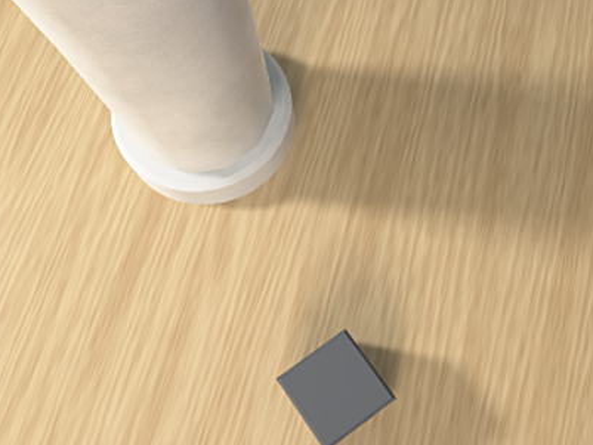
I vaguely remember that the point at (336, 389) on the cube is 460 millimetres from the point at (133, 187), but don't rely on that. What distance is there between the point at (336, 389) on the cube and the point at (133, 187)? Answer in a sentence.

A straight line from the point at (336, 389) on the cube to the point at (133, 187) would be 151 millimetres long.

